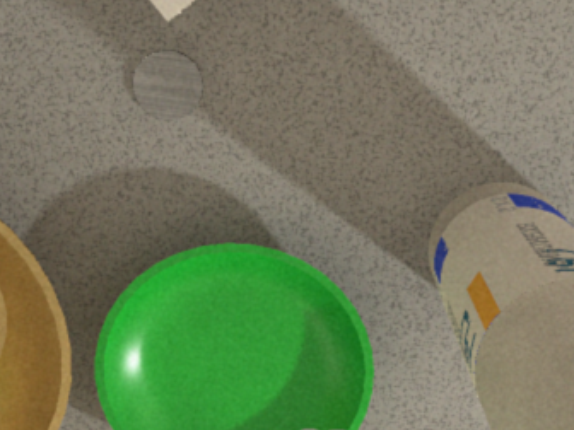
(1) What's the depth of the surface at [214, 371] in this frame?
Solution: 0.336 meters.
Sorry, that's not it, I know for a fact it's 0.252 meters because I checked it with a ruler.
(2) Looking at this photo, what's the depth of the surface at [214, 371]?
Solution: 0.252 meters.
